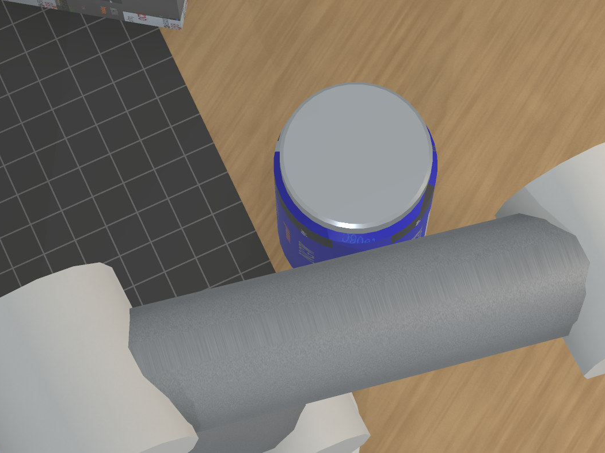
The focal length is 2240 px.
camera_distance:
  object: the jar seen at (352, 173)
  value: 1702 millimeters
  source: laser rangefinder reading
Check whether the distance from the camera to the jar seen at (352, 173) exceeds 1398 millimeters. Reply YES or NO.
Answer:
YES
